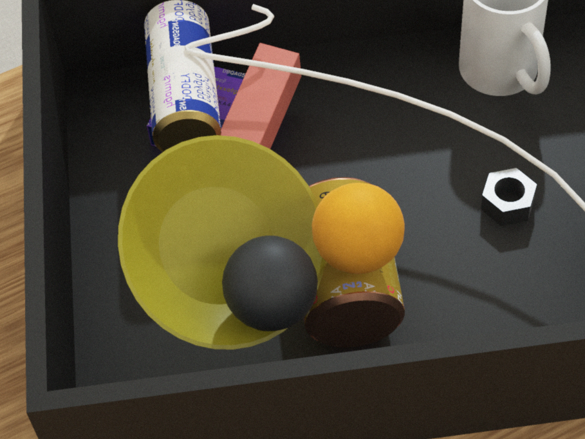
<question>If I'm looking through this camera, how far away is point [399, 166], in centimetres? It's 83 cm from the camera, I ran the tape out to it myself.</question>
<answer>83 cm</answer>
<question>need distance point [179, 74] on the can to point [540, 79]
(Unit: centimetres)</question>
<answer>21 cm</answer>
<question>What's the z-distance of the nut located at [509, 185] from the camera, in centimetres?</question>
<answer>81 cm</answer>
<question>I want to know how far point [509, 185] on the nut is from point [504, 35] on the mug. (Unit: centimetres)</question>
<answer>8.8 cm</answer>
